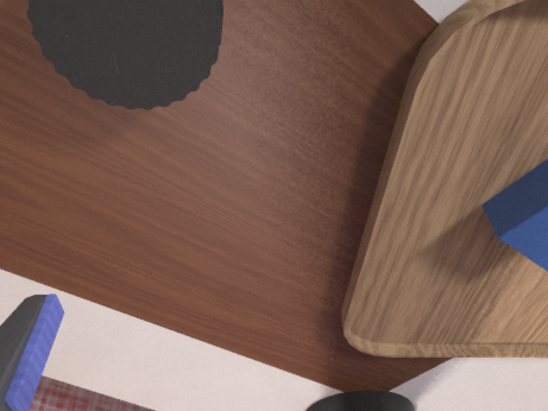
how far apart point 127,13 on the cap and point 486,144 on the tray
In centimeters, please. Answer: 15.1 cm
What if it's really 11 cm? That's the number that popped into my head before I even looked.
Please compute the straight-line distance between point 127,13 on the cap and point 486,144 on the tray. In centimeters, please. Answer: 15.1 cm
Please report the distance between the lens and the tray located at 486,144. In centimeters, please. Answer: 21.2 cm
